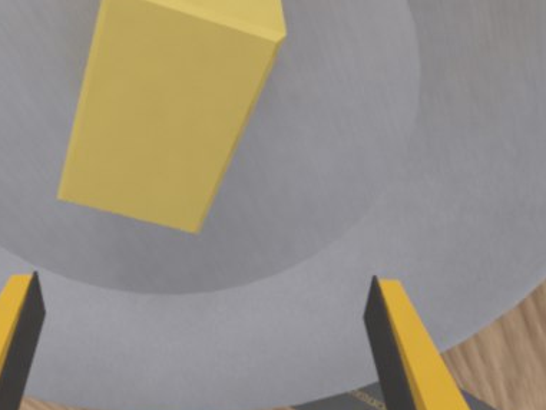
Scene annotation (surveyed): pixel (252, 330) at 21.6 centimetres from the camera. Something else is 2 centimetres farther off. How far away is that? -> 23.6 centimetres
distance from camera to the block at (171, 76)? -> 11.5 centimetres
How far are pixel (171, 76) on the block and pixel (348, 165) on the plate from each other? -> 7.6 centimetres
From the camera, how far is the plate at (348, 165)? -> 17.8 centimetres
